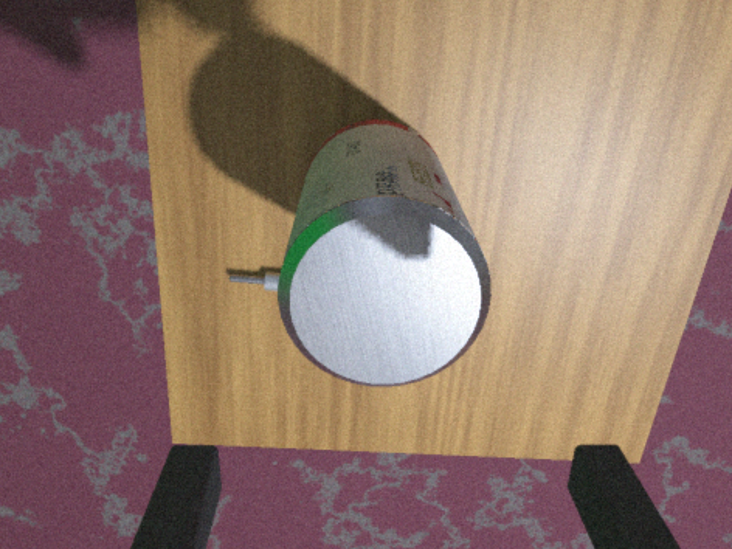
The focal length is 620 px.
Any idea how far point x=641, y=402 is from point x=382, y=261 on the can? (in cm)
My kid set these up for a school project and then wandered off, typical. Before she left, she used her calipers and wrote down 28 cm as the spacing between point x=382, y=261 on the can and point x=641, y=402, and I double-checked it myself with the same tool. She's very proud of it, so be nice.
28 cm
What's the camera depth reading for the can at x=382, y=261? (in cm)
Around 21 cm
